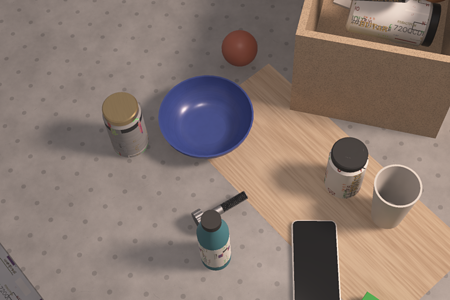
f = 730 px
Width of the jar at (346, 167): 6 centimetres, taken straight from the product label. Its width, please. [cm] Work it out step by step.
Real span = 6.0 cm (your figure)
So the width is 6.0 cm.
